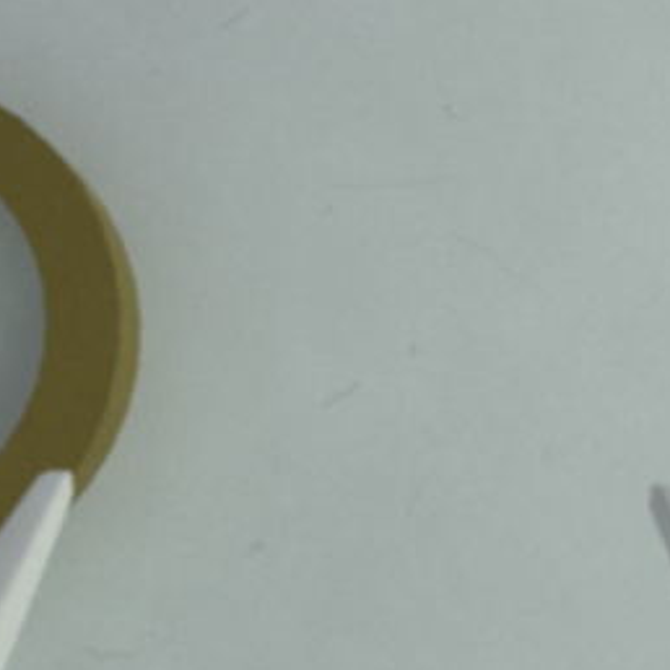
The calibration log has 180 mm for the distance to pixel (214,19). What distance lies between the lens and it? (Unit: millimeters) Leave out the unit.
180
